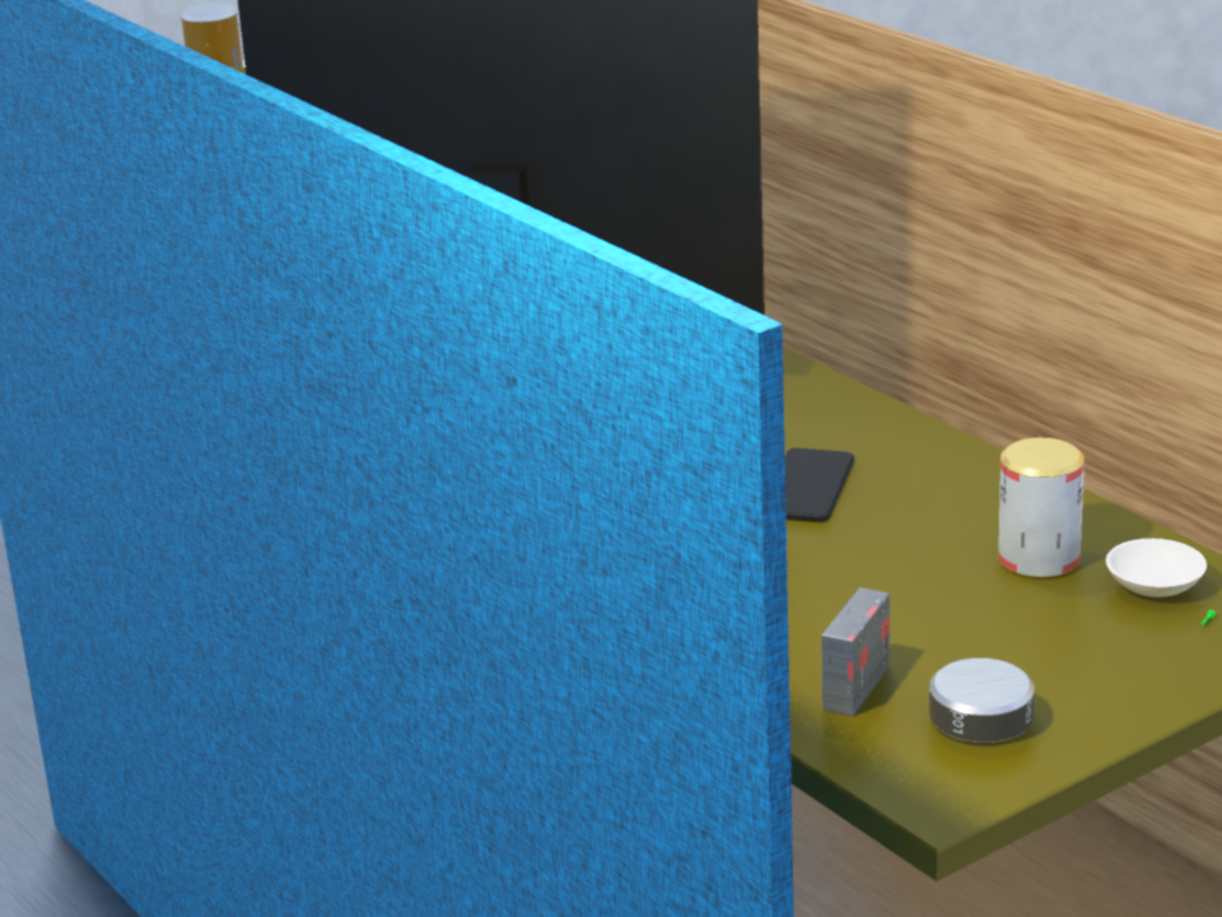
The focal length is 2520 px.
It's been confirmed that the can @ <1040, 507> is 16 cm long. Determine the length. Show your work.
True size = 16.0 cm (as stated)
So the length is 16.0 cm.
